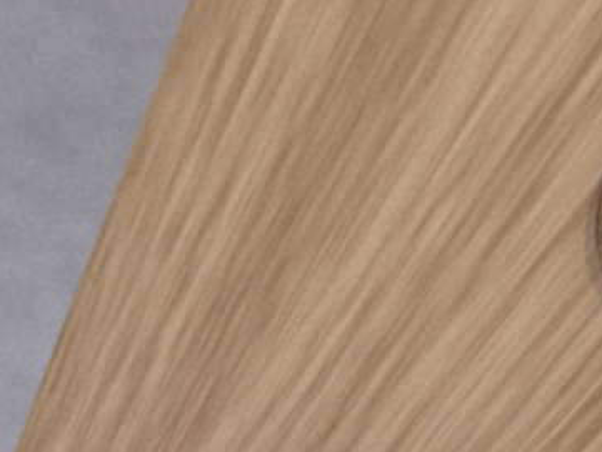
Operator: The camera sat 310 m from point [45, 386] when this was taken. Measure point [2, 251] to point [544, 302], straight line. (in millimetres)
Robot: 1210 mm
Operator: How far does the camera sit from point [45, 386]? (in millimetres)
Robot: Roughly 313 mm. The 310 m figure must have the wrong number or unit.
